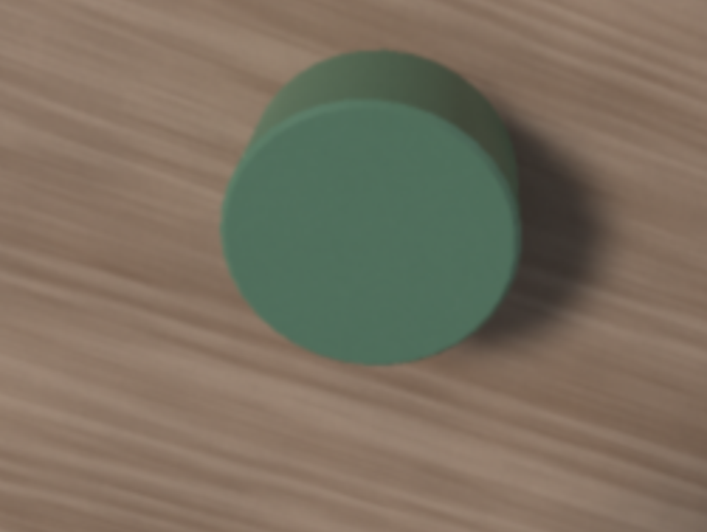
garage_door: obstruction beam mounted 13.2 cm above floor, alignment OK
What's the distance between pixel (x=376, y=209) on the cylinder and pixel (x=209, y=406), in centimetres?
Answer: 7.5 centimetres
